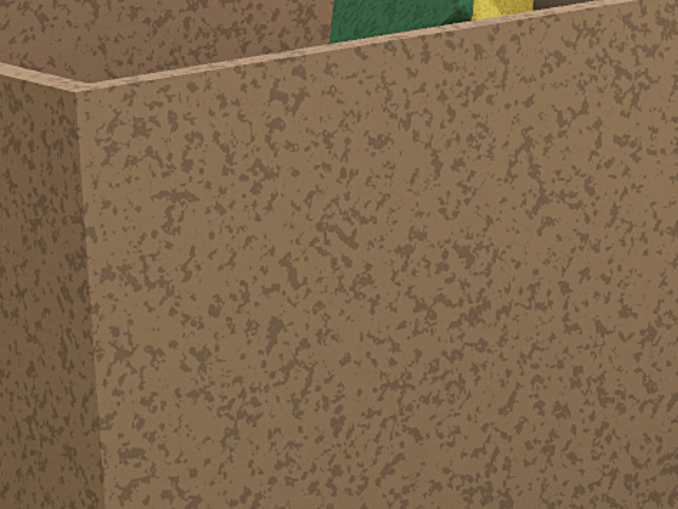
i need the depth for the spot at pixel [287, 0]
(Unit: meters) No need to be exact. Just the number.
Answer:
1.8
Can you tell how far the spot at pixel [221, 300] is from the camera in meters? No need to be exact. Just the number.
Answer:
1.5
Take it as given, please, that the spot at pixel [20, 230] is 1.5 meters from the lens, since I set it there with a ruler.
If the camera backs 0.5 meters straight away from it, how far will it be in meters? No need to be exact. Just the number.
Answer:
2
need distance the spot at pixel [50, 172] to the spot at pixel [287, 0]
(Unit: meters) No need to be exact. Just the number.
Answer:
0.3
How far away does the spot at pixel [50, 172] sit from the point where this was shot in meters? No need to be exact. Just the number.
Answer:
1.5
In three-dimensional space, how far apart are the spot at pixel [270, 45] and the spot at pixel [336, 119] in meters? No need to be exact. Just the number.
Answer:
0.3
